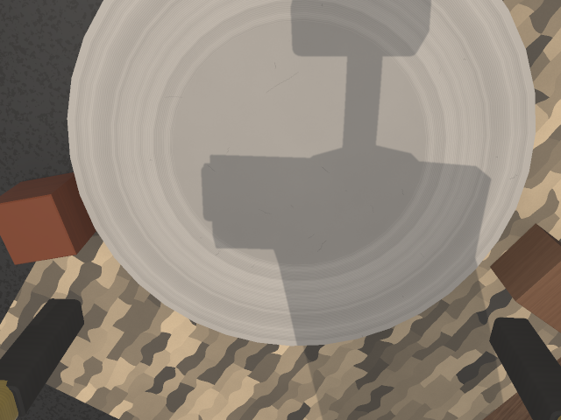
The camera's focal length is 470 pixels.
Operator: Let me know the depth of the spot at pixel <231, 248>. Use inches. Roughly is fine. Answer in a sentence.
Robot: The camera is separated from the spot at pixel <231, 248> by 12 in.
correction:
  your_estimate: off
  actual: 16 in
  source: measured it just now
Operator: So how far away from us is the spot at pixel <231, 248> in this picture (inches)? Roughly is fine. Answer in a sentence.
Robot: The spot at pixel <231, 248> is at a depth of 16 in.
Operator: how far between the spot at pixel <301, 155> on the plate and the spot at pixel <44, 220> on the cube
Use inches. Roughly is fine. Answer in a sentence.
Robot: The 3D distance between the spot at pixel <301, 155> on the plate and the spot at pixel <44, 220> on the cube comes to 8 in.
